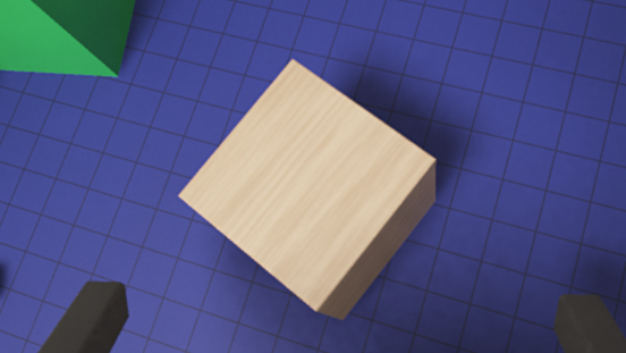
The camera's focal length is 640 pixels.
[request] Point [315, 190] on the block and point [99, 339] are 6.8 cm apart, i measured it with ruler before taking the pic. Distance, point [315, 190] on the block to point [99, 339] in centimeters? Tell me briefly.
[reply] Straight-line distance, point [315, 190] on the block to point [99, 339]: 6.8 cm.
